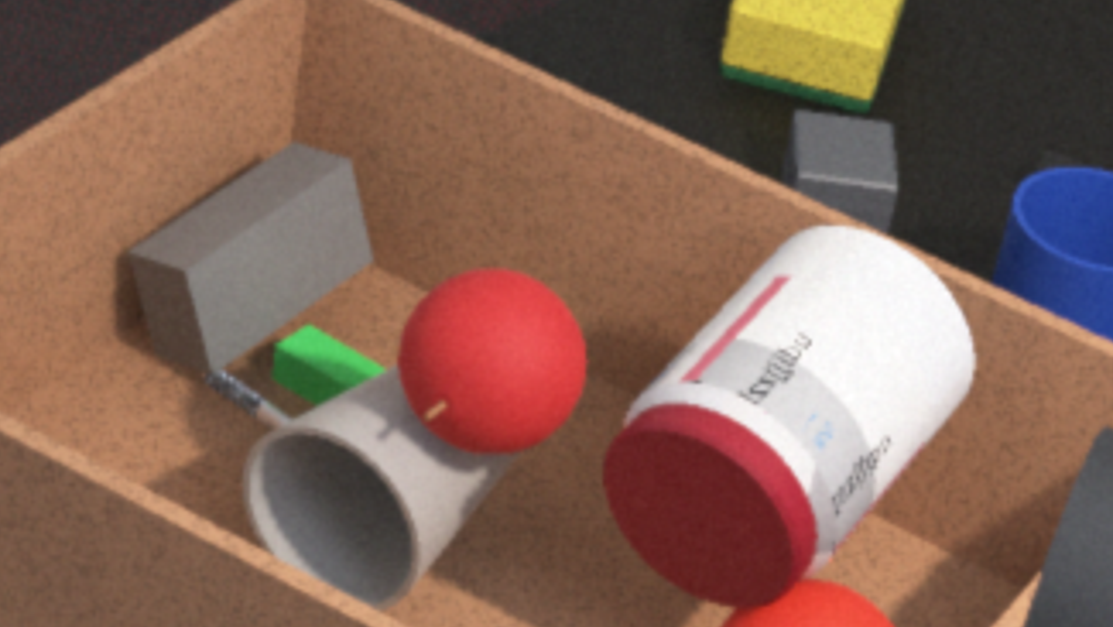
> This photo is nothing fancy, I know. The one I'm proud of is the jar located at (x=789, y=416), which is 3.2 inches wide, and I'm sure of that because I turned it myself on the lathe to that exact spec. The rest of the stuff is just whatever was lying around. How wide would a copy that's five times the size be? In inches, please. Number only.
16
